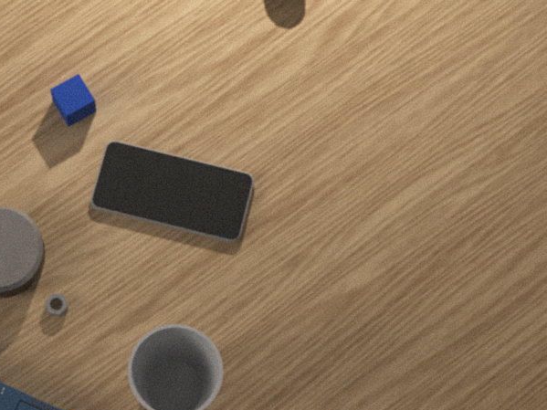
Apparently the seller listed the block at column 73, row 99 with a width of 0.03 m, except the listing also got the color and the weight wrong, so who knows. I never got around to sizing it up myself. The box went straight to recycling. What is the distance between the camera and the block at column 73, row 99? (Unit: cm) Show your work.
Actual size ≈ 3.5 cm
Opposite edges: (58, 108), (89, 91)
Size in pixels = √((89 − 58)² + (108 − 91)²) = 35 px
Focal length ≈ 1430 px
Distance from the camera = focal length × actual size / size in pixels = 1430 × 3.5 / 35 = 143.0 cm
